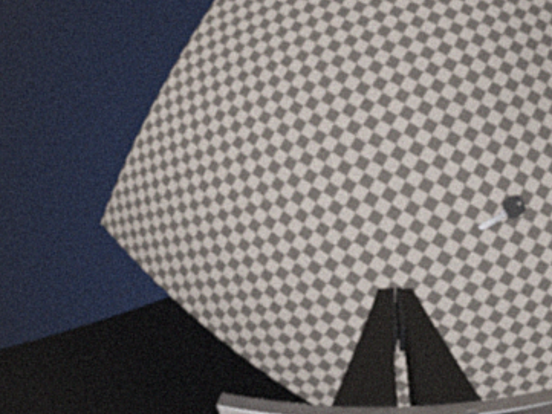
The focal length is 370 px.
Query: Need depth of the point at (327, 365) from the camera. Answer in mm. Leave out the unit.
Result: 366
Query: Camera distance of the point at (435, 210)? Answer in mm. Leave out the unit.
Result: 316
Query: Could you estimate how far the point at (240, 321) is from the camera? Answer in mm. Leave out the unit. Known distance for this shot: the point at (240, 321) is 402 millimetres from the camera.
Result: 402
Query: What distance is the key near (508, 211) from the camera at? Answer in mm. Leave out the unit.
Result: 286
